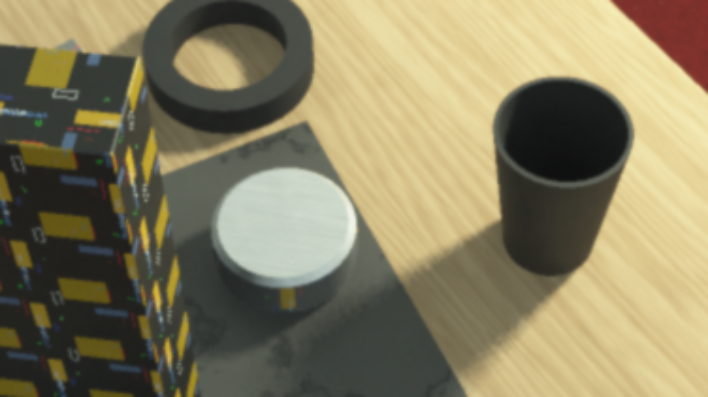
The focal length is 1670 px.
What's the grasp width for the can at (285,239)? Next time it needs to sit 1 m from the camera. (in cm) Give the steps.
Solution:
Distance ≈ 96.7 cm
Endpoints: (214, 244), (355, 235)
Size in the image = √((355 - 214)² + (244 - 235)²) = 141 px
Real size = distance × size in the image / focal length = 96.7 × 141 / 1670 = 8.2 cm
